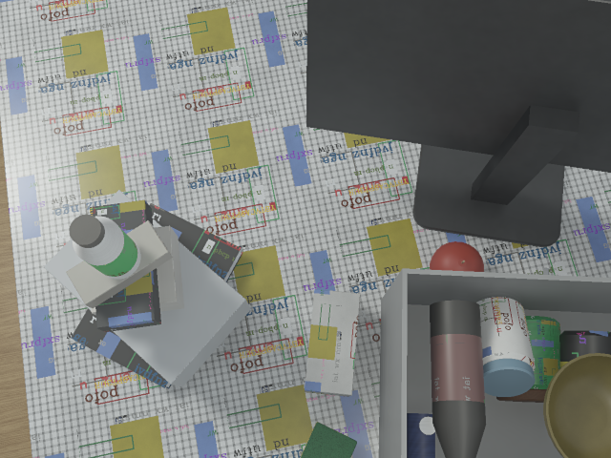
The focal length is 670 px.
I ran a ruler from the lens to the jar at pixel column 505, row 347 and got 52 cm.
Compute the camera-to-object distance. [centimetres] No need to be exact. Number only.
52

